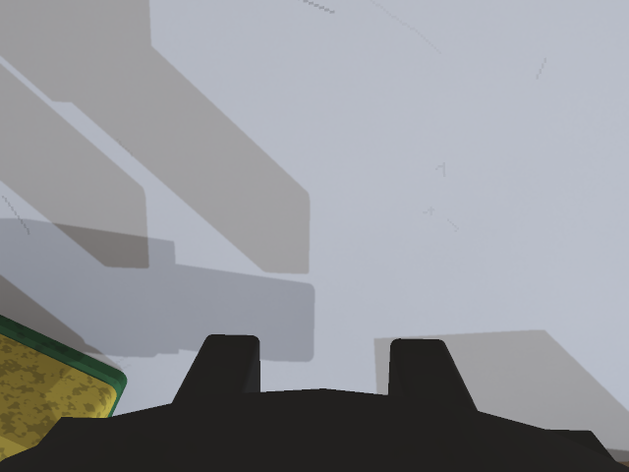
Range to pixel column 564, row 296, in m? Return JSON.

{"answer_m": 0.13}

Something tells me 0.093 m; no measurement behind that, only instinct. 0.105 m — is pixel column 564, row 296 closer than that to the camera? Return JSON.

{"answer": false}

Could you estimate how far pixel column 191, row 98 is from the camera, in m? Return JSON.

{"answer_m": 0.123}

